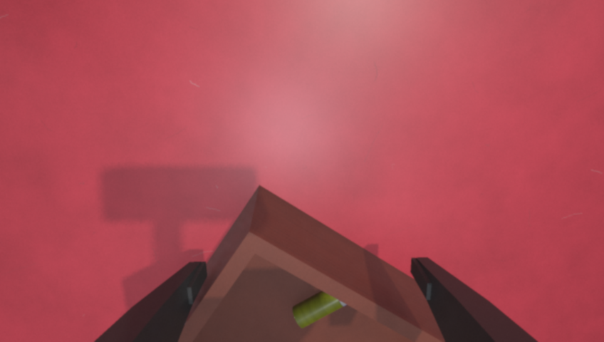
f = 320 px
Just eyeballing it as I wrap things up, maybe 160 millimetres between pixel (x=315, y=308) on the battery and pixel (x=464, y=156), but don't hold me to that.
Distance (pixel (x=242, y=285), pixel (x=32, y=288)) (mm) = 130
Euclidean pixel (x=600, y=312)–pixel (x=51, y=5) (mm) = 391
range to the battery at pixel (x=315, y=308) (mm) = 199
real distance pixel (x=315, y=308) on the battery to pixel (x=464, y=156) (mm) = 129
